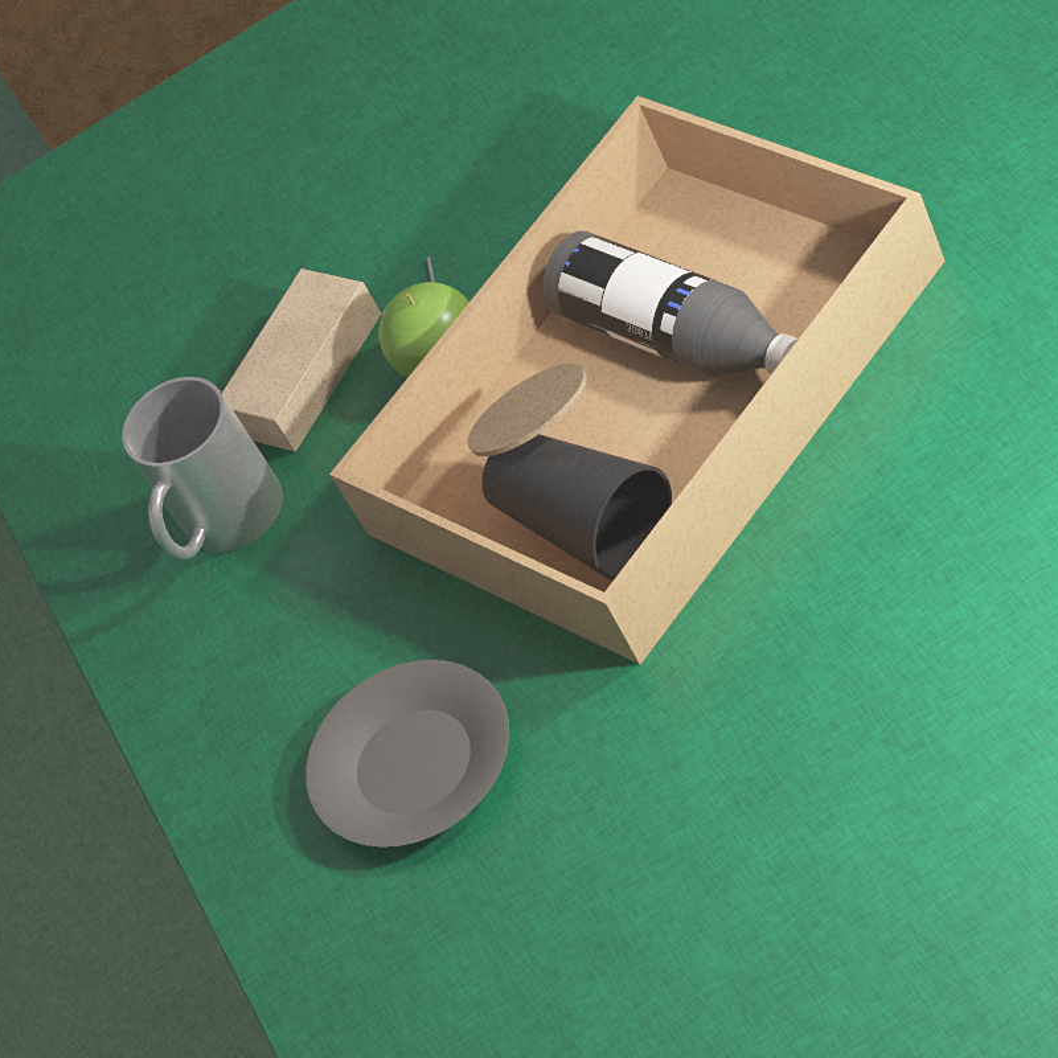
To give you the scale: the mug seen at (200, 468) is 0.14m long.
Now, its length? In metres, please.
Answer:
0.14
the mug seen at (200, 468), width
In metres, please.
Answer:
0.09
